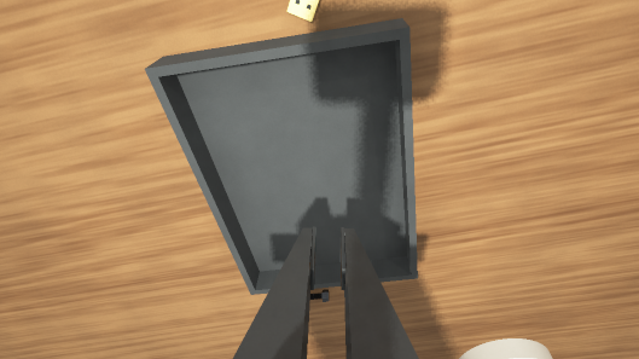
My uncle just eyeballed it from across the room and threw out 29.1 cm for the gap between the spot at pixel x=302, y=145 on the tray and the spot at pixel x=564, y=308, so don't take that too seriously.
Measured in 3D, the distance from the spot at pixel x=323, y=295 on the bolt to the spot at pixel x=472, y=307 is 12.7 cm.
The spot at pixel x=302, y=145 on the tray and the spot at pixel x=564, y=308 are 26.4 cm apart.
